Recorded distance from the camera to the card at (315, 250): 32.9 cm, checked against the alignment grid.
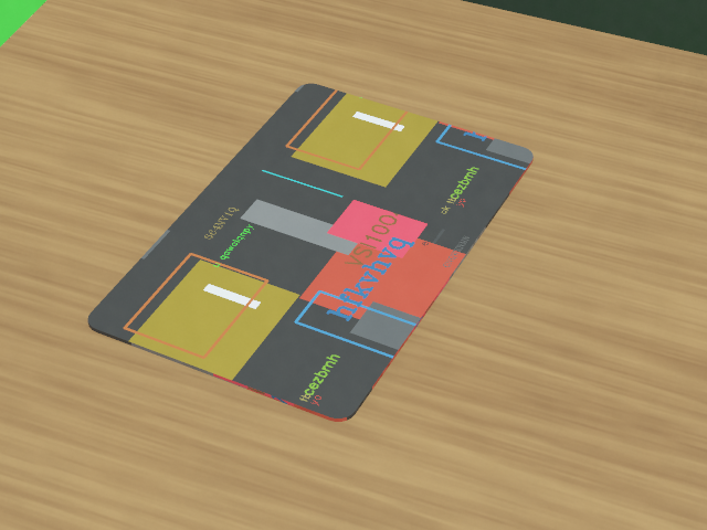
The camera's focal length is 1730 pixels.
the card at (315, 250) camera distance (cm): 32.9
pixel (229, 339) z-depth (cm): 31
